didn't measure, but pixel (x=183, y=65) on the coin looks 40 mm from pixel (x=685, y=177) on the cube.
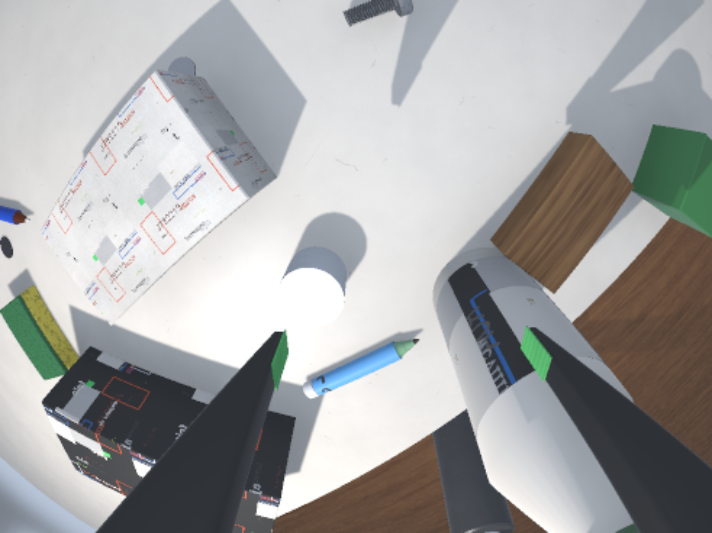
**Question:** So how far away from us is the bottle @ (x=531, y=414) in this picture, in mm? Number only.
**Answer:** 95

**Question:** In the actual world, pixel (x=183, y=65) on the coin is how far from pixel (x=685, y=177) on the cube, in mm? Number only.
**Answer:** 302

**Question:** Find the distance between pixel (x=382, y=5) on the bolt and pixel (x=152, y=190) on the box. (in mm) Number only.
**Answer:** 143

